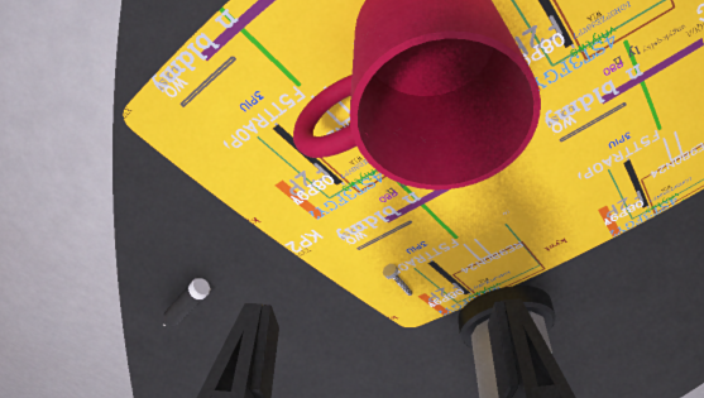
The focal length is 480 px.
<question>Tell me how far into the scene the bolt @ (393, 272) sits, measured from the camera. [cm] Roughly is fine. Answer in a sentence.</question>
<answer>I'd say 37 centimeters.</answer>
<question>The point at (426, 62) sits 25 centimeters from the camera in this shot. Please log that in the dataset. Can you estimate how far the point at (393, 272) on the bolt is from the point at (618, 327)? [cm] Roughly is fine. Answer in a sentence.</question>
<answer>I get 29 centimeters.</answer>
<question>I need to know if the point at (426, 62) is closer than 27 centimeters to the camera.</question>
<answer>yes</answer>
